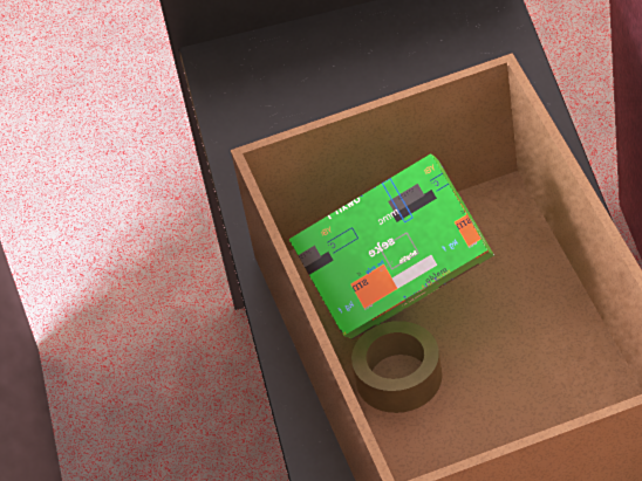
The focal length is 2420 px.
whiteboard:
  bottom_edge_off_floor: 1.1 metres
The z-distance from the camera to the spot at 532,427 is 3.09 metres.
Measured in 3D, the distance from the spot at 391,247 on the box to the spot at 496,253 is 0.23 metres.
